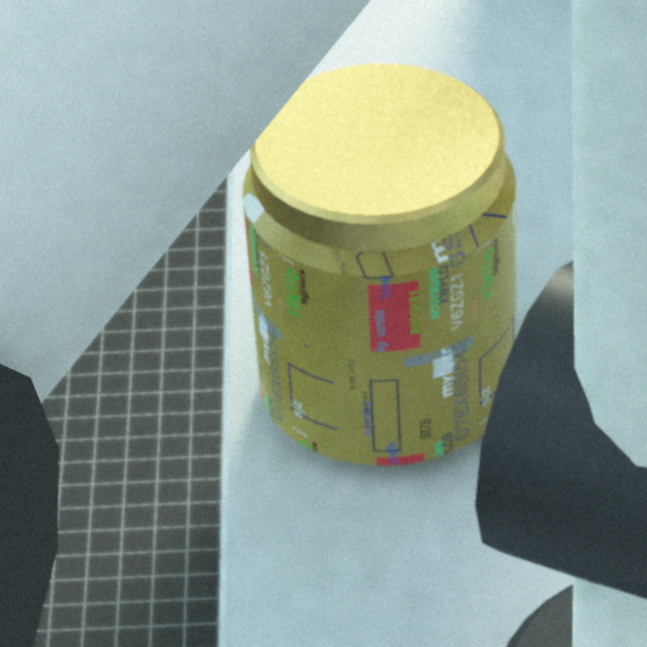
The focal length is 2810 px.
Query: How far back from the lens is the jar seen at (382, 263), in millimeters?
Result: 860 mm
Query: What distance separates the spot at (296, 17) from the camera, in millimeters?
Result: 440 mm
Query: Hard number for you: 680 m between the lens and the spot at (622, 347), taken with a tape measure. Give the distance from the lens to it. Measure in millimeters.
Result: It looks closer to 677 mm, so I'd double-check that 680 m.
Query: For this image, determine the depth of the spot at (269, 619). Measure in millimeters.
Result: 876 mm
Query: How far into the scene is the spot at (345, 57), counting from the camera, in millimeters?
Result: 1090 mm
